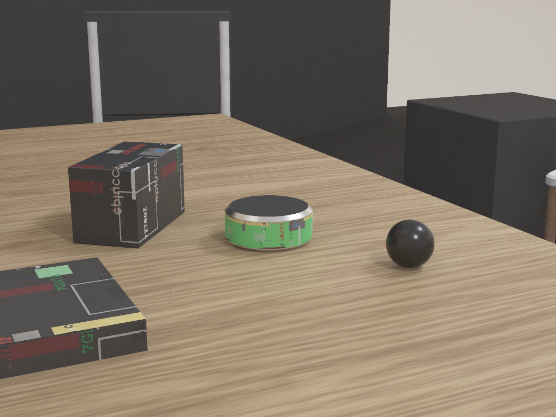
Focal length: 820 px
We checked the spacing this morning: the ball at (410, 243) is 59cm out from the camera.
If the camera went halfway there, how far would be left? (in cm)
29.5
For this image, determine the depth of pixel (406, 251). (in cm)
59.1
